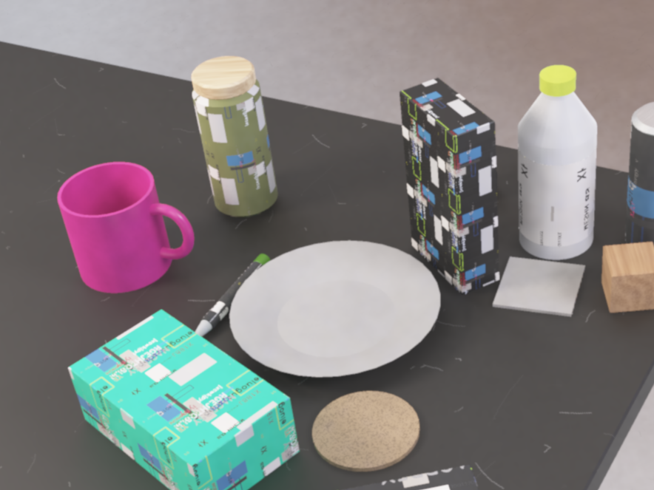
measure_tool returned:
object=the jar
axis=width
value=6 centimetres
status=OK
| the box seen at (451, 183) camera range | 100 centimetres |
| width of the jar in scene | 6 centimetres |
